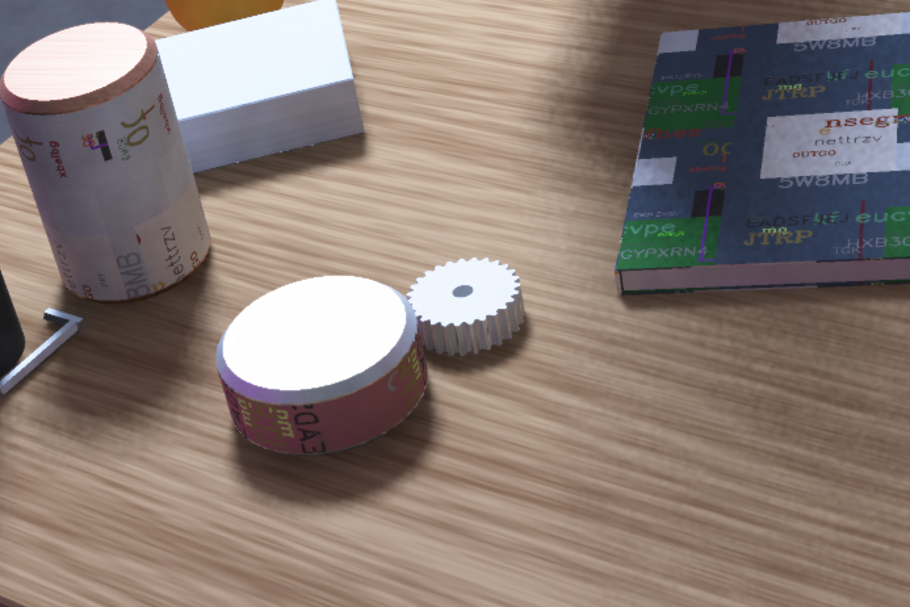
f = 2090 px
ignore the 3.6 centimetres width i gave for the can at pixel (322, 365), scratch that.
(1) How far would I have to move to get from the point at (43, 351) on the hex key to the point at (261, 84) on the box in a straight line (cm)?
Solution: I get 19.2 centimetres.
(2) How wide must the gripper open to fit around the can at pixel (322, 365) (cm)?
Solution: Just about 8.2 centimetres.
